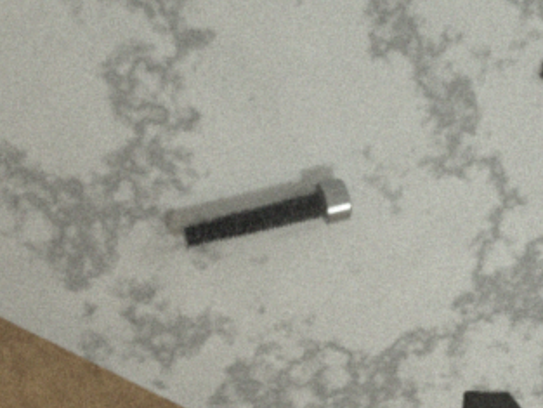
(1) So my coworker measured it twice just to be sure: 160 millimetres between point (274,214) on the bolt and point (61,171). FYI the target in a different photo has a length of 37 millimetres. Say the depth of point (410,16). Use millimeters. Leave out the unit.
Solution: 529
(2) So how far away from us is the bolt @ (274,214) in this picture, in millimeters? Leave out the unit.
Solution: 530
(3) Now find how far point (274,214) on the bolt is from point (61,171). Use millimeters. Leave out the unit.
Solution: 160
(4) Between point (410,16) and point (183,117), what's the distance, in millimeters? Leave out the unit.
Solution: 186
